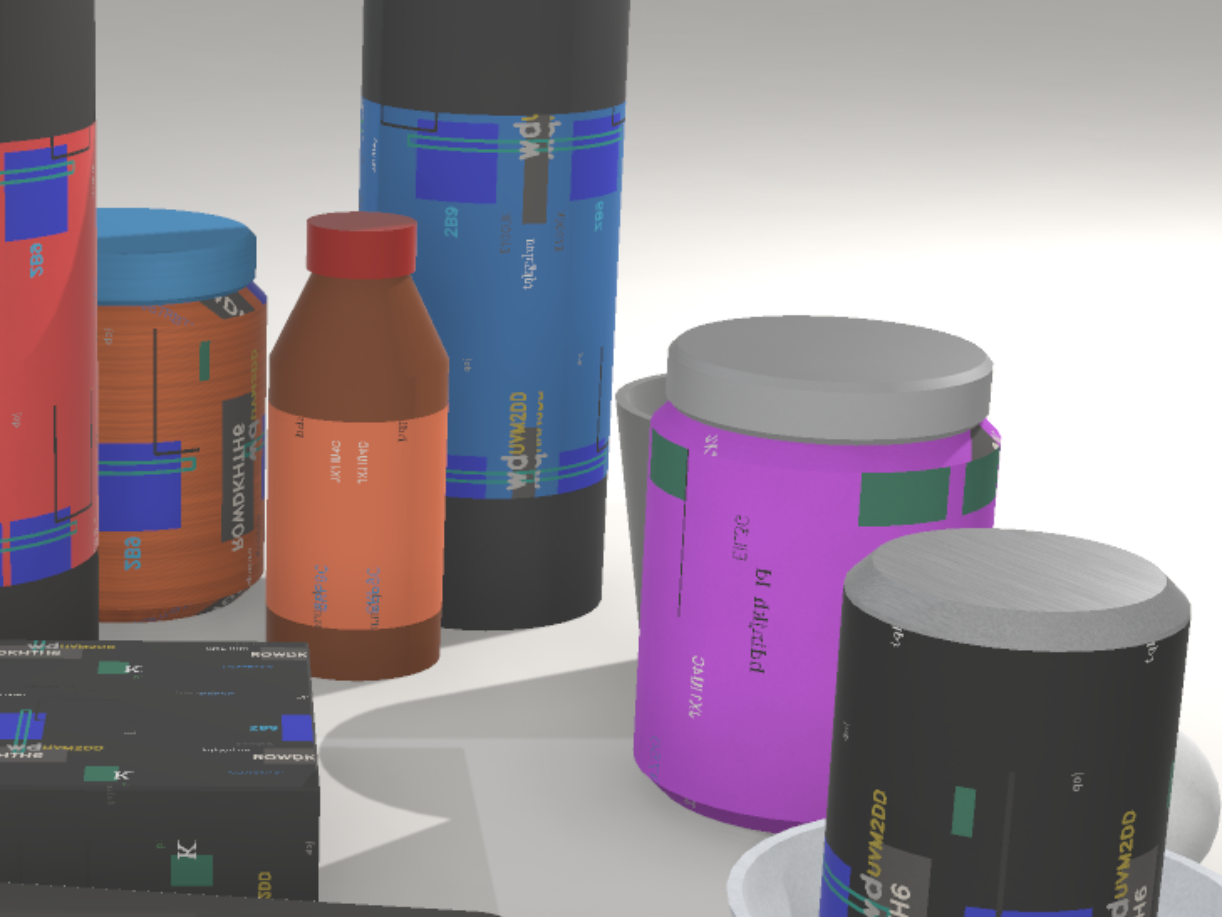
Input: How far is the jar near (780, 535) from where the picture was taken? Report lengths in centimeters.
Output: 68.6
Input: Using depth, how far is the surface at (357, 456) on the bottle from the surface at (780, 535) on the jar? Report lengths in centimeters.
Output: 14.8
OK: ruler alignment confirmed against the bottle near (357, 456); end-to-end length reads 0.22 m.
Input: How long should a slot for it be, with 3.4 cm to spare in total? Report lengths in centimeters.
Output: 25.4
